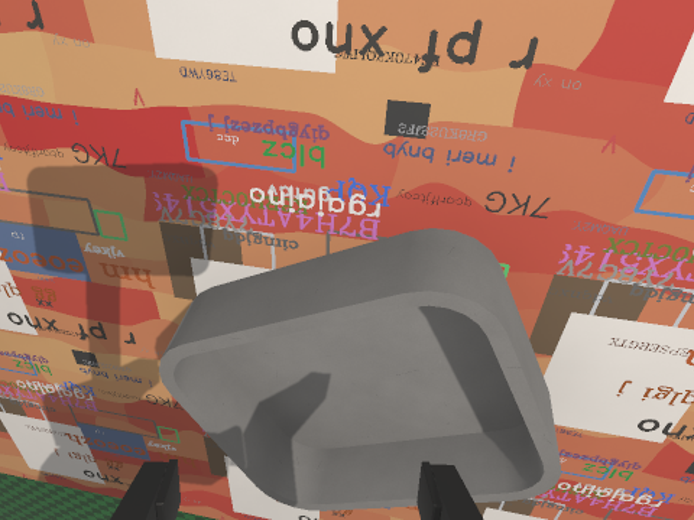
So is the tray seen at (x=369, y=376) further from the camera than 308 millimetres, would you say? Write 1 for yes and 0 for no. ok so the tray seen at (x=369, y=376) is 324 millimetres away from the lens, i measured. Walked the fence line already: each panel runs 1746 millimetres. 1
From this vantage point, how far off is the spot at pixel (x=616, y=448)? 334 millimetres
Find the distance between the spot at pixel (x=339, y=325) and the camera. 301 millimetres
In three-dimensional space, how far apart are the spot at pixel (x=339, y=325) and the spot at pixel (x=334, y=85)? 133 millimetres
